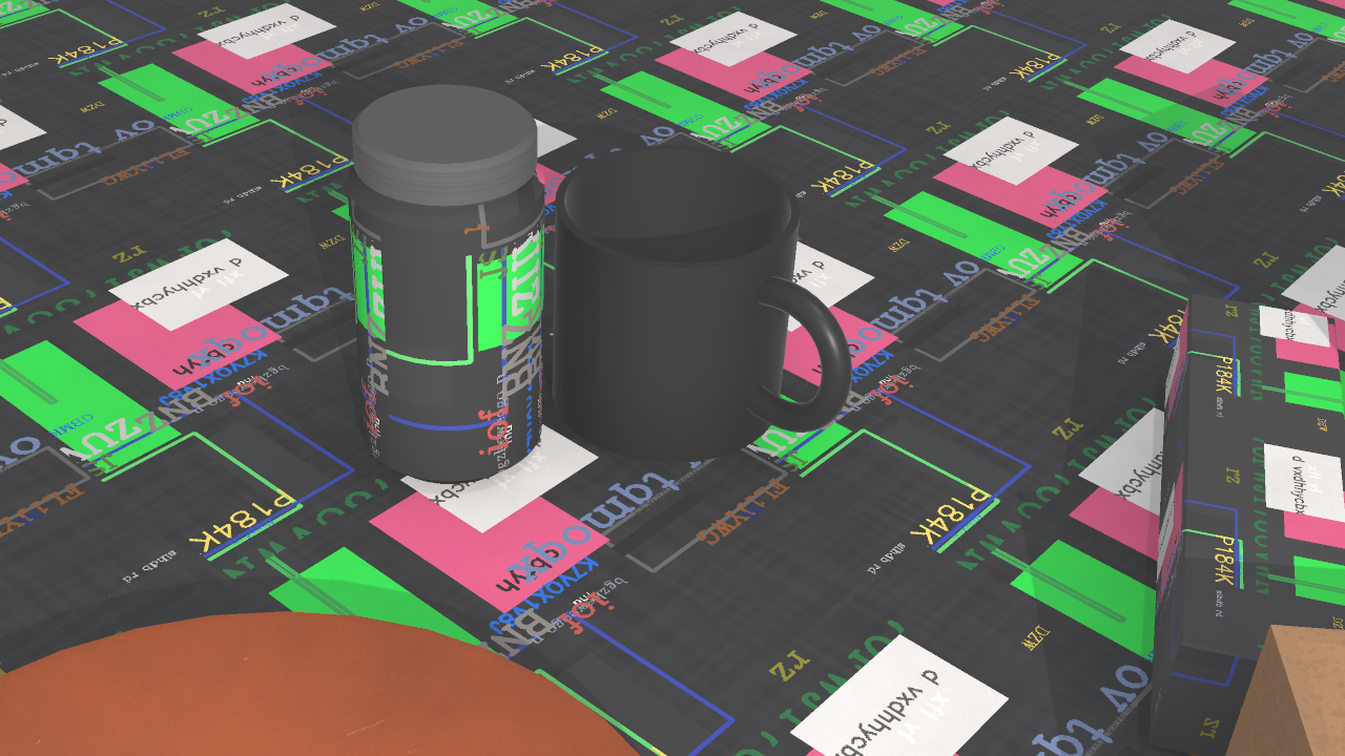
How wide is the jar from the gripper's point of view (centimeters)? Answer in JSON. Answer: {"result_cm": 5.9}
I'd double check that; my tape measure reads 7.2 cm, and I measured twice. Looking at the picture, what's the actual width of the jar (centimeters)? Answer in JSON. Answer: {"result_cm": 7.2}
